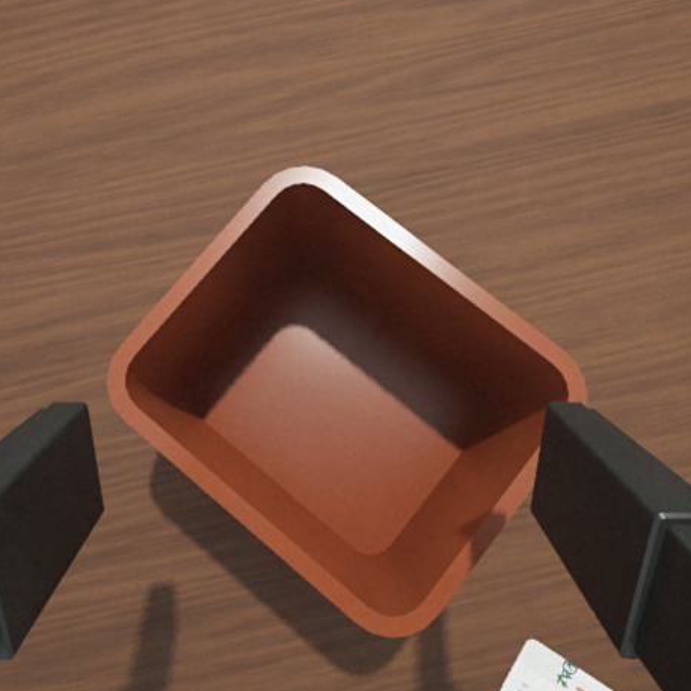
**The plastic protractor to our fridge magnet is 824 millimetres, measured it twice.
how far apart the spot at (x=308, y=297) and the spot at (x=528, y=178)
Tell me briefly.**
It comes to 121 millimetres.

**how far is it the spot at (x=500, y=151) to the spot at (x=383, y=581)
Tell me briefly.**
About 202 millimetres, straight-line.

